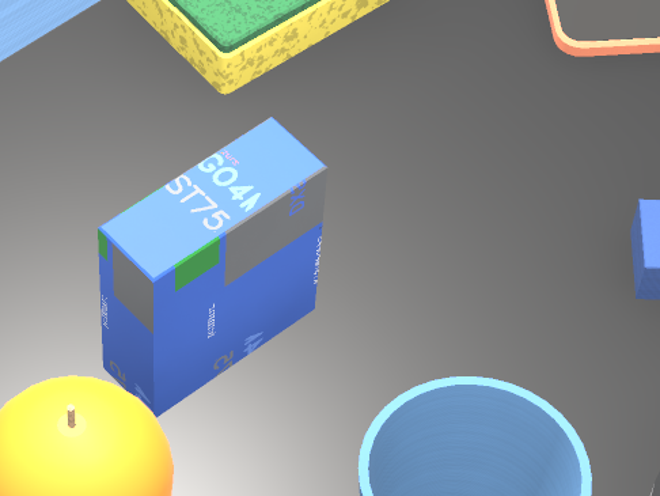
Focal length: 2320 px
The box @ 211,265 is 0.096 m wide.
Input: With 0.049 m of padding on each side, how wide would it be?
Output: 0.194 m.
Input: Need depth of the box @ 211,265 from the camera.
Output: 0.777 m.
